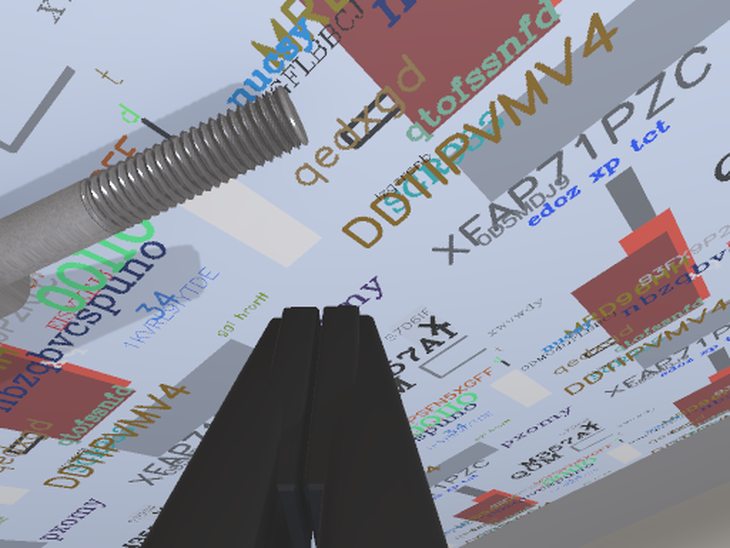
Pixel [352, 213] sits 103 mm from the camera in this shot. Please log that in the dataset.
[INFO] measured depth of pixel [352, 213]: 103 mm
